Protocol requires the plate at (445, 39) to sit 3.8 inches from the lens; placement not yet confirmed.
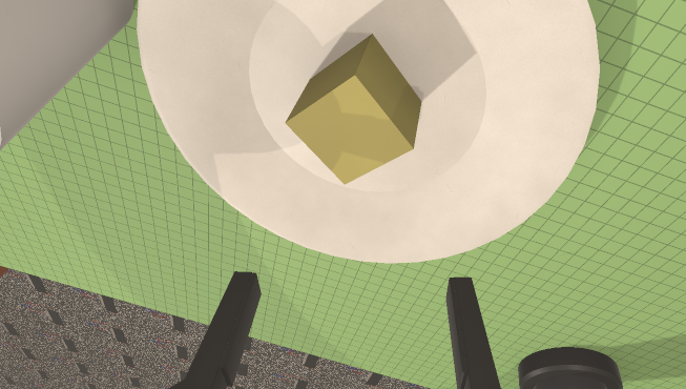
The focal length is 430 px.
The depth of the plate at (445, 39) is 8.2 inches.
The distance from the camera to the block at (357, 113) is 7.7 inches.
